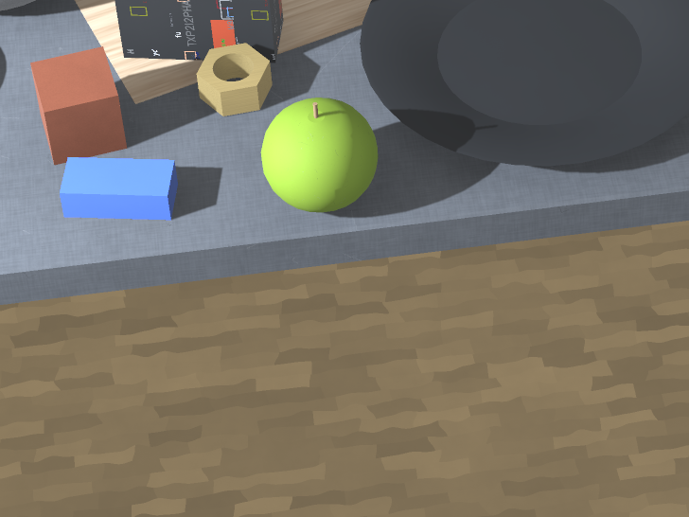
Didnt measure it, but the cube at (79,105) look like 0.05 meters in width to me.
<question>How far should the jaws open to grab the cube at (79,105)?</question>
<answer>about 0.04 meters</answer>
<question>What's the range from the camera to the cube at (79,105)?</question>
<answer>about 1.44 meters</answer>
